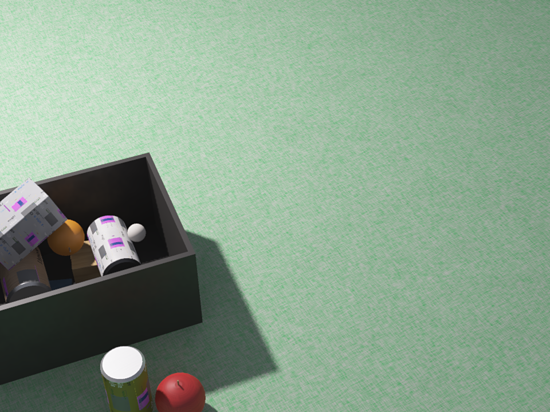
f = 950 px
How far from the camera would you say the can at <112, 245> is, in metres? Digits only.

1.55

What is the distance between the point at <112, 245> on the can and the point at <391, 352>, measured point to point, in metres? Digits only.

0.49

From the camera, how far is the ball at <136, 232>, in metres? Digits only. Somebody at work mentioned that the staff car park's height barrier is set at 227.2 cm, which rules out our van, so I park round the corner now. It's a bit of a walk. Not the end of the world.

1.57

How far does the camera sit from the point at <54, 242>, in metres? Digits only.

1.59

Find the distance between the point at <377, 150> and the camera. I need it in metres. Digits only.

1.92

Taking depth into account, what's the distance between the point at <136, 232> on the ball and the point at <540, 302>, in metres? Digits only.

0.69

